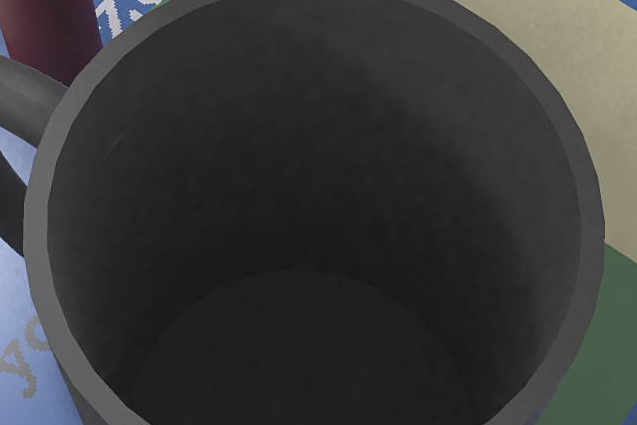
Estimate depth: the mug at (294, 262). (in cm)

30.1 cm

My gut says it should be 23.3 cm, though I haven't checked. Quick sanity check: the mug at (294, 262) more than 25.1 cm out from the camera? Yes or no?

yes

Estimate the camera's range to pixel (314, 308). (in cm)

30.2 cm

